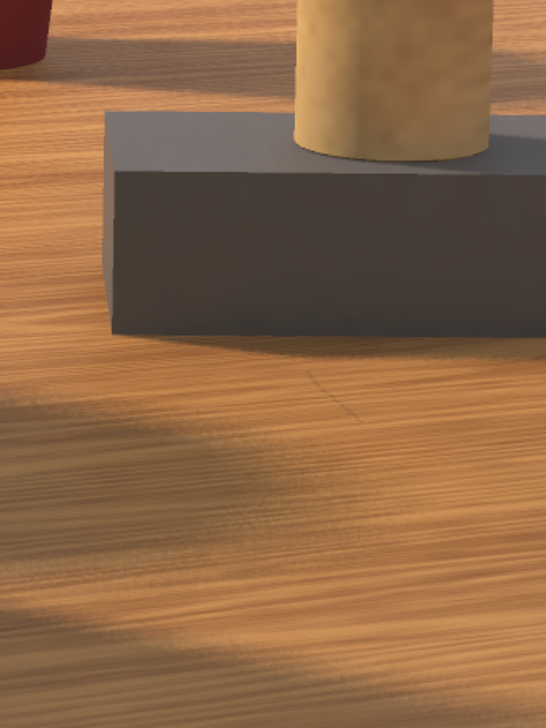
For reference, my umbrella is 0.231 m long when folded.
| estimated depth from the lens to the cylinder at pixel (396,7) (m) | 0.668 |
